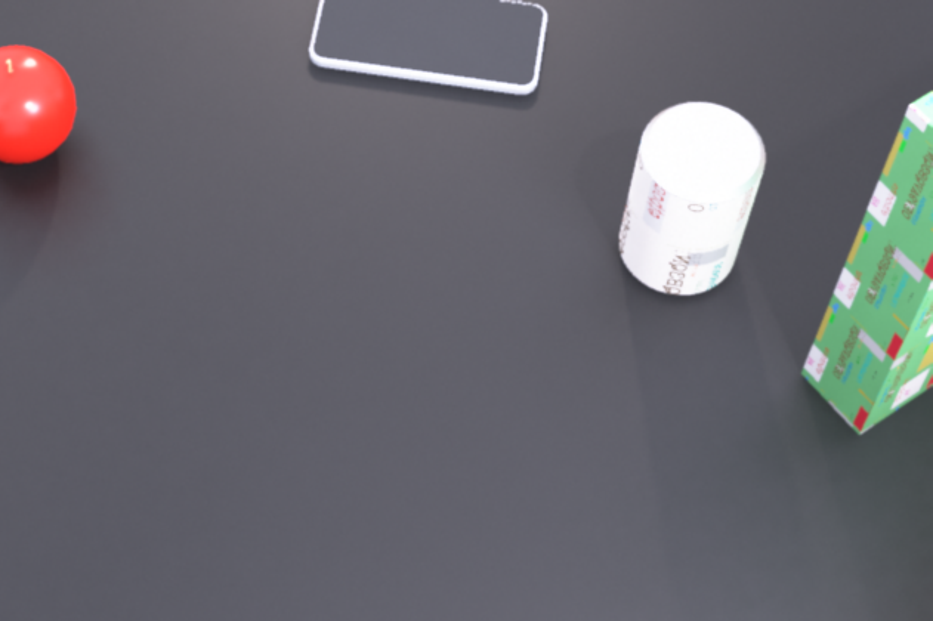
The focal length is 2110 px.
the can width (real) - 0.07 m
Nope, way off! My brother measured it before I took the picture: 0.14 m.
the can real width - 0.14 m
